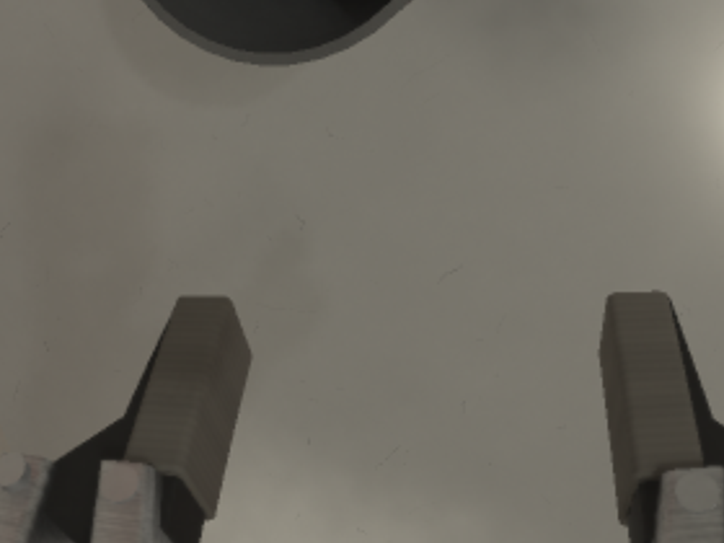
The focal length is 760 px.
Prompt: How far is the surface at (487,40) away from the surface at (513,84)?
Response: 1.9cm

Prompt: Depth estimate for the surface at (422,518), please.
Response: 38.9cm

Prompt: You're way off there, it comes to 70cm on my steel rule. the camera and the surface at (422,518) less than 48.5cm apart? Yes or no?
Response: no

